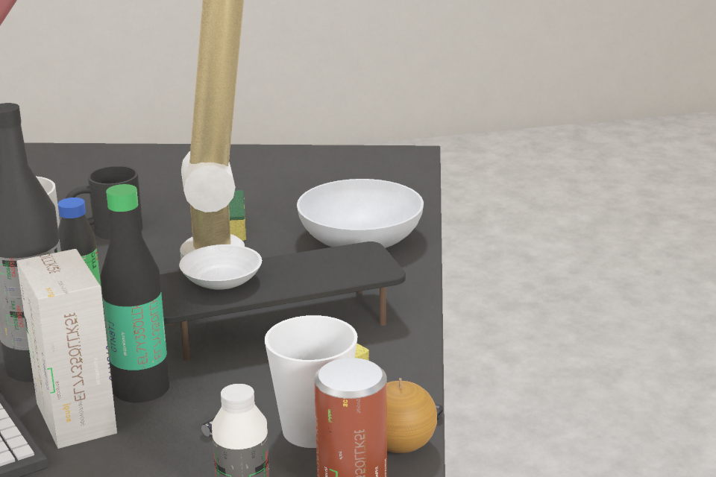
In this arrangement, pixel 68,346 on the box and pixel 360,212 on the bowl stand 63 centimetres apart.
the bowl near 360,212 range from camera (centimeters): 181.3
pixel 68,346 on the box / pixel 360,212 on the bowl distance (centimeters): 63
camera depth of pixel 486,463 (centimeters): 261.5
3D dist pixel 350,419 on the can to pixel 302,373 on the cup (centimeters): 9.9
